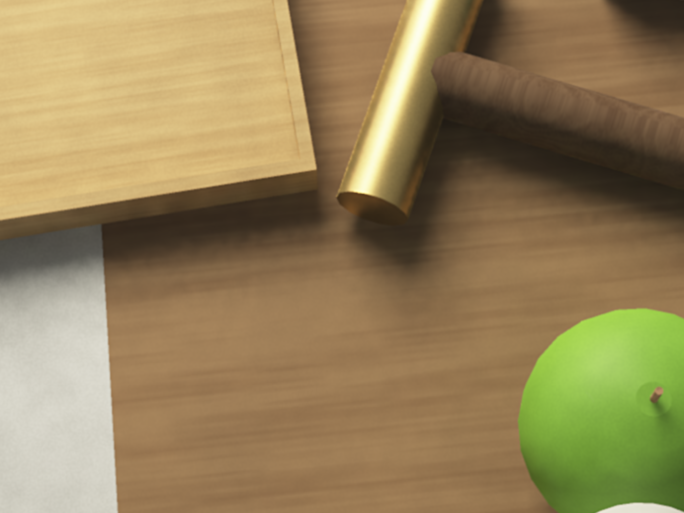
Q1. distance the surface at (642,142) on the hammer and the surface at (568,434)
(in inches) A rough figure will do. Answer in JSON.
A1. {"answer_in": 5}

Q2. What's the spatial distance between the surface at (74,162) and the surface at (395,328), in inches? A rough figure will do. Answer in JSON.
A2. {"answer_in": 5}

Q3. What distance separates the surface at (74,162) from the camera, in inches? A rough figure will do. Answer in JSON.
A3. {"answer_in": 24}

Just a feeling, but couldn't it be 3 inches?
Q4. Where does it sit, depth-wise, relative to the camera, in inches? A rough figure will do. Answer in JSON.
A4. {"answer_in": 24}

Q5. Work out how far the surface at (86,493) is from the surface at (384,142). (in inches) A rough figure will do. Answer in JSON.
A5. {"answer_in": 6}

